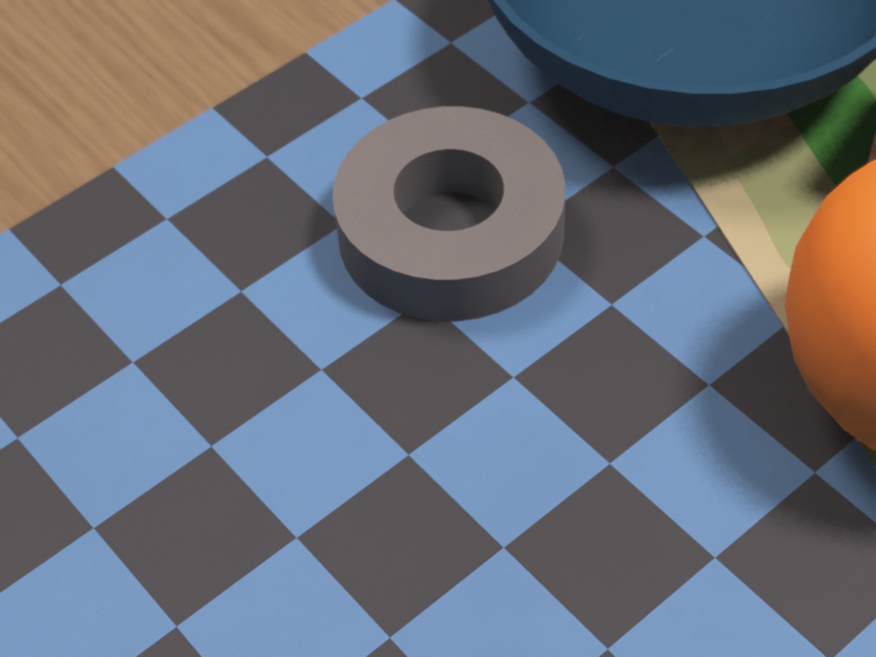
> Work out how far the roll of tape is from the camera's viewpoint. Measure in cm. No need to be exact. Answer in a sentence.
It's about 44 cm away.
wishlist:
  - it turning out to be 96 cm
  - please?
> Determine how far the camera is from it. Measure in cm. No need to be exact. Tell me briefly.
About 44 cm.
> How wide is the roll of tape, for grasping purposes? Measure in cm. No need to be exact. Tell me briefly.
7 cm
